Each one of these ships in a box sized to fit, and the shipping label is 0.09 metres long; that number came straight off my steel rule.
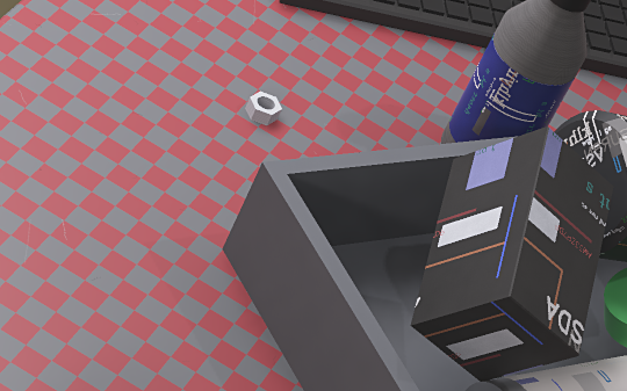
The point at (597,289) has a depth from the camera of 1.52 metres.
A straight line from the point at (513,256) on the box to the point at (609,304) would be 0.15 metres long.
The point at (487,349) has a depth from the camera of 1.32 metres.
